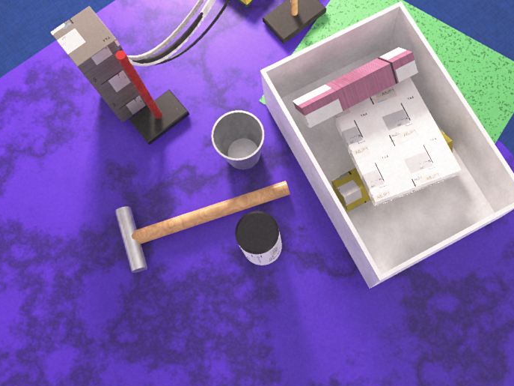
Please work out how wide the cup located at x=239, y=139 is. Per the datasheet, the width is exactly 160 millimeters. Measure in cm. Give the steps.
True span ≈ 16.0 cm (from the question)
There's nothing to calculate: the width is 16.0 cm.
